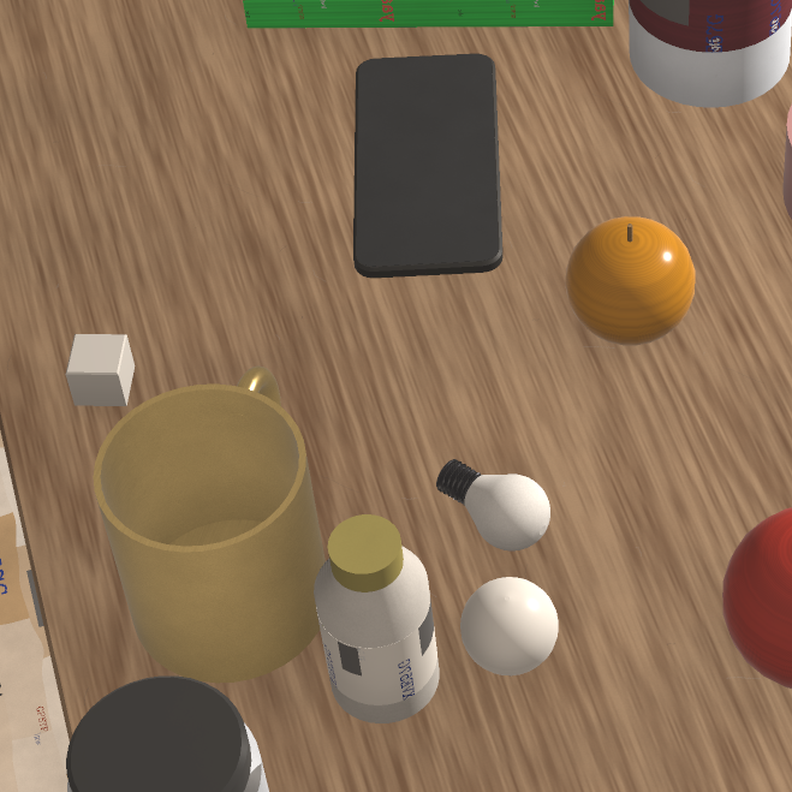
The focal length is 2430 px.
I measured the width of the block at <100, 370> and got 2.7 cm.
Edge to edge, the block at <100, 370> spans 2.7 cm.
